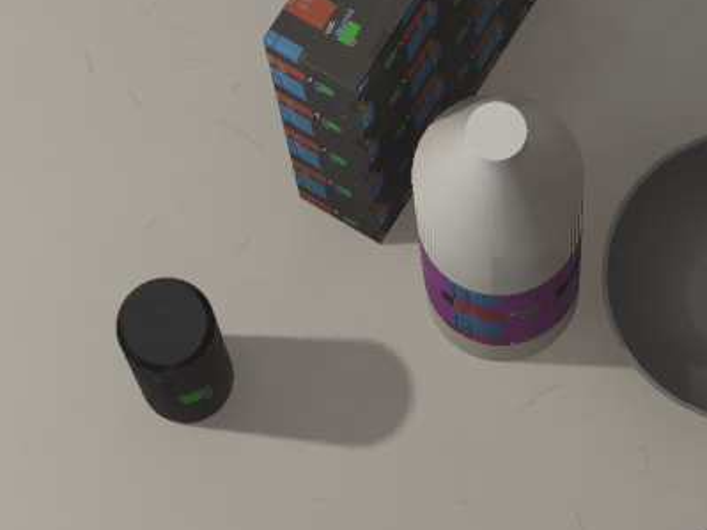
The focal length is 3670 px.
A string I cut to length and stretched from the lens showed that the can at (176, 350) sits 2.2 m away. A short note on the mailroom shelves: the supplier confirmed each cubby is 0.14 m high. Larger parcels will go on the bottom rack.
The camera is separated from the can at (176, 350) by 2.2 m.
